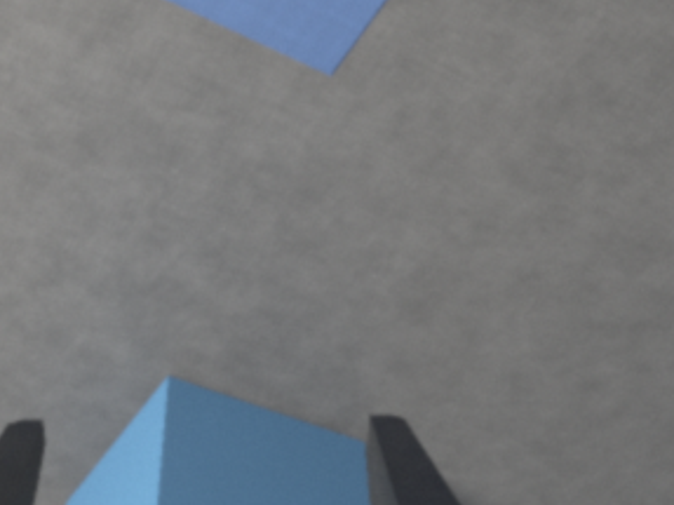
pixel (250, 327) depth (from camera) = 5.4ft
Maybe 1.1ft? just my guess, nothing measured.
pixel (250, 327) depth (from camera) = 5.4ft
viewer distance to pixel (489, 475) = 6.5ft
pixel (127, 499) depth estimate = 5.5ft
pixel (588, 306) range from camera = 5.4ft
